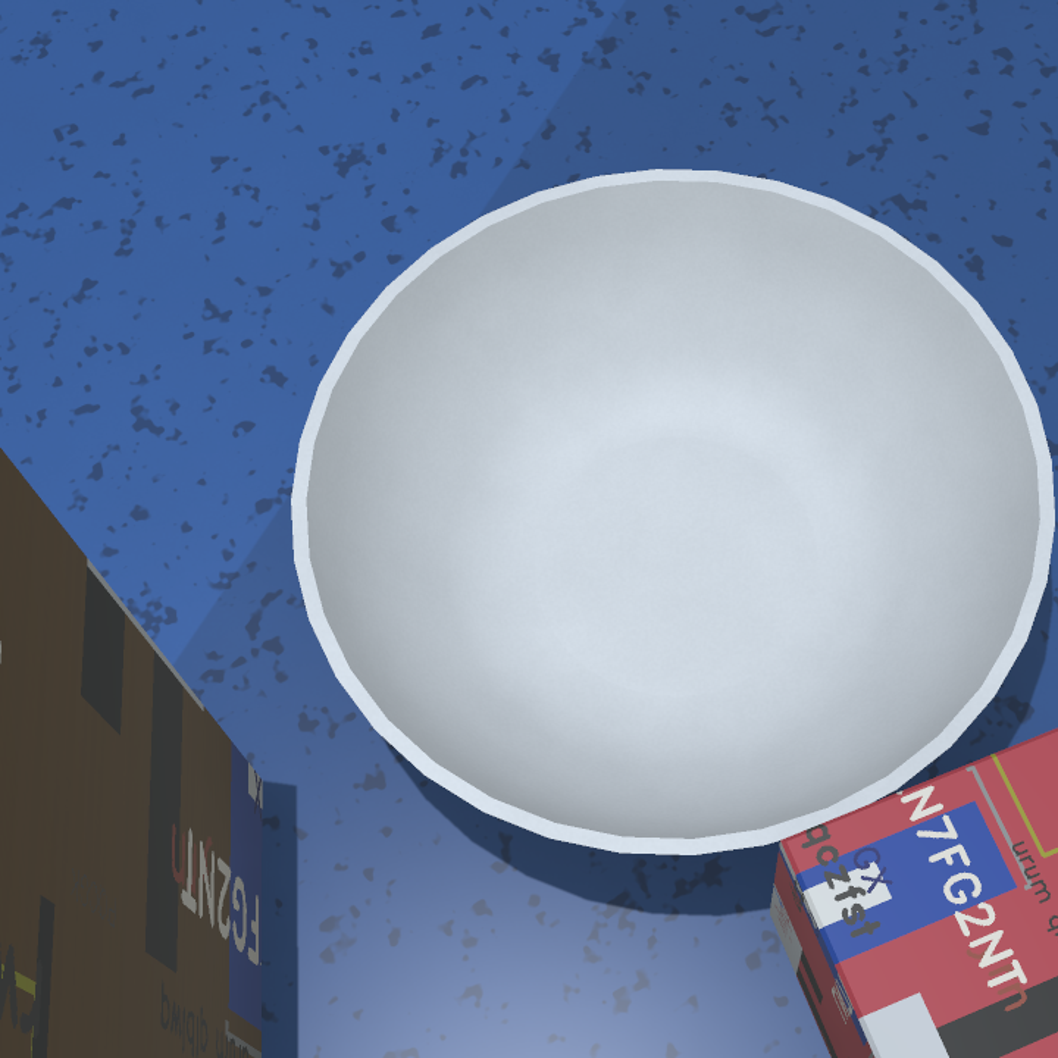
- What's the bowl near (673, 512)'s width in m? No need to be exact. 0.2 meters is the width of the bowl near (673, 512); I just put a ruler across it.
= 0.2
